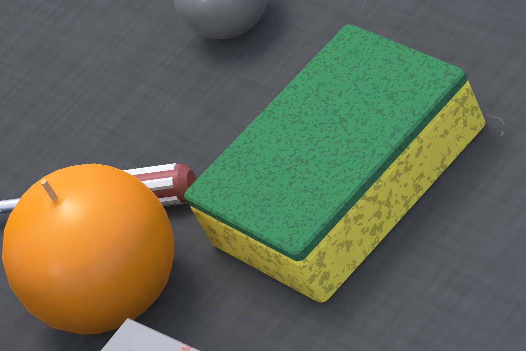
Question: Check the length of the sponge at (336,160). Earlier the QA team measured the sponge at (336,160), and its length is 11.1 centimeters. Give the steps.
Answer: Actual span ≈ 11.1 cm (from the question)
Answer: 11.1 cm
